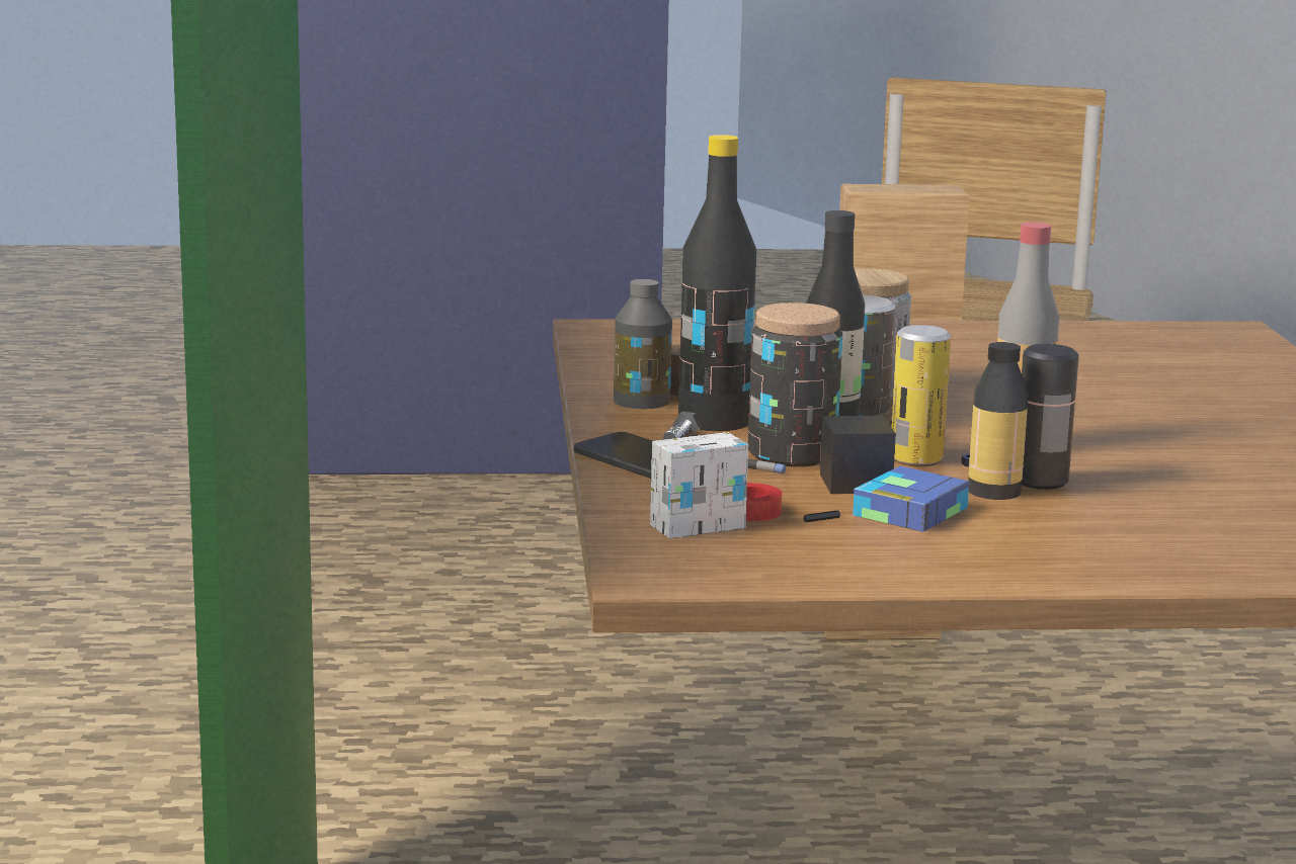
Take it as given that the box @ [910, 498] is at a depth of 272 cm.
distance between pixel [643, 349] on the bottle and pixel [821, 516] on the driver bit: 53 cm
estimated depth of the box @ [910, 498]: 272 cm
